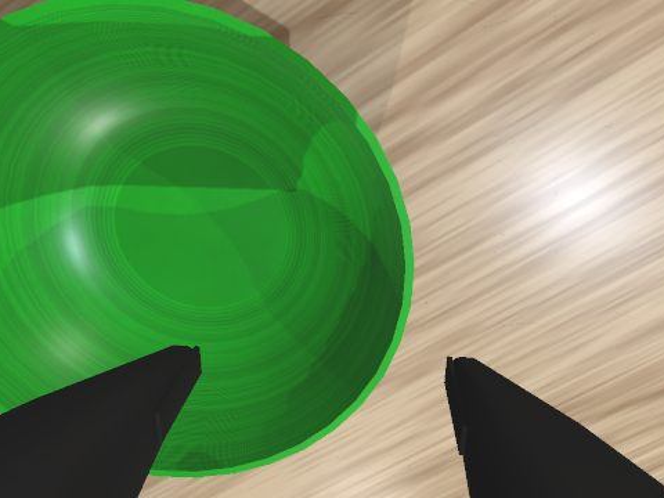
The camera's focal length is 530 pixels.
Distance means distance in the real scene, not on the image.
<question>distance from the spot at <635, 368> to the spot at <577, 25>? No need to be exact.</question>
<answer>about 16 centimeters</answer>
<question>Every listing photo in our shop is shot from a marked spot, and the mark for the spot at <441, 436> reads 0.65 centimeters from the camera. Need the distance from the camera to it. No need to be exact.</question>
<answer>About 26 centimeters, going by the photo. Is 0.65 centimeters a typo?</answer>
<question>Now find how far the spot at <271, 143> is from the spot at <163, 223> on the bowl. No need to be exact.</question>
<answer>about 6 centimeters</answer>
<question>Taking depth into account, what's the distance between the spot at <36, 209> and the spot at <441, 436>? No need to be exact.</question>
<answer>about 21 centimeters</answer>
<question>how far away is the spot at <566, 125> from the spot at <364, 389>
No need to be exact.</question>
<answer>about 13 centimeters</answer>
